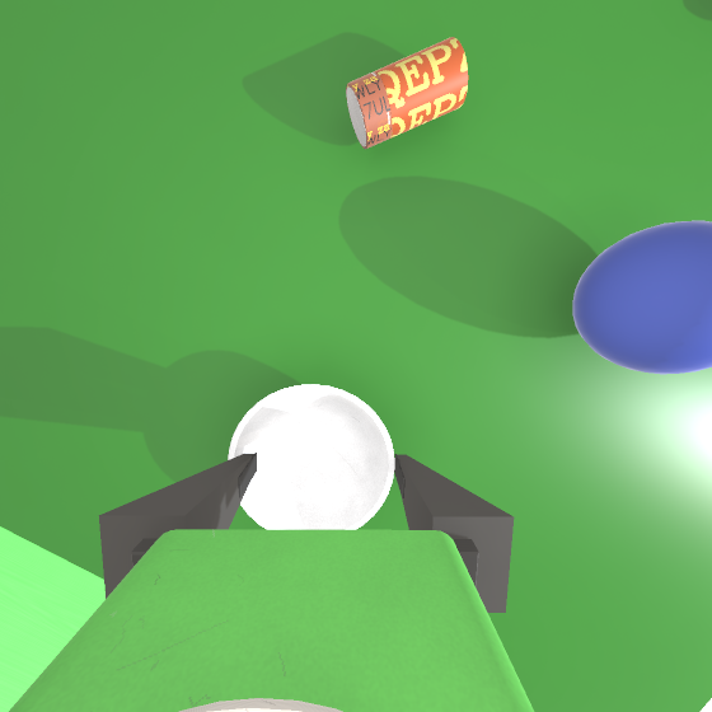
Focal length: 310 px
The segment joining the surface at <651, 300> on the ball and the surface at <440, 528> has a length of 11.8 centimetres.
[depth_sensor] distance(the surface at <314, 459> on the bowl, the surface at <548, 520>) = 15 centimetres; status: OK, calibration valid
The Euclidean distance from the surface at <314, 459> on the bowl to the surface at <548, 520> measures 15 centimetres.
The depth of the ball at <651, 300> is 12 centimetres.
